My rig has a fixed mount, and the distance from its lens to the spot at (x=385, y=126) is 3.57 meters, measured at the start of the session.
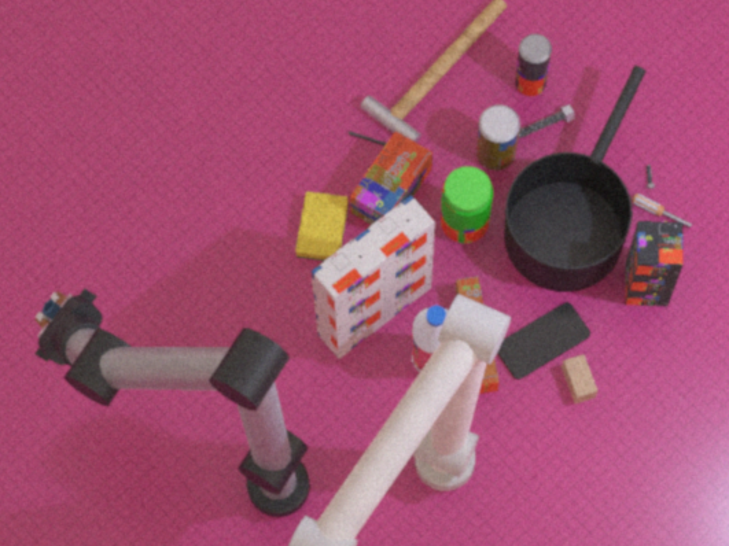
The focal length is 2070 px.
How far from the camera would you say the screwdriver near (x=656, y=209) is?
3.5 meters
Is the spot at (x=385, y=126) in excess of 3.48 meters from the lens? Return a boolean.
True
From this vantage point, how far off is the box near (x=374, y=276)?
3.21 meters
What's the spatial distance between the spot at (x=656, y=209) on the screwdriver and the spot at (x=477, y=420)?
0.48 meters
